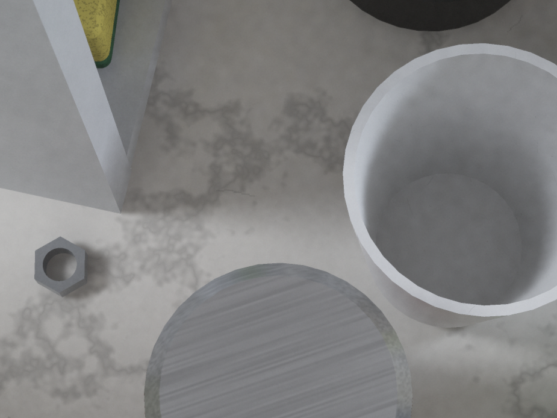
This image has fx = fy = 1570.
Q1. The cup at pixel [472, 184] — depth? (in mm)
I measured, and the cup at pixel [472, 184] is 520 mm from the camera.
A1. 520

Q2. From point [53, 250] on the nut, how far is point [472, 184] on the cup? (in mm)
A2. 140

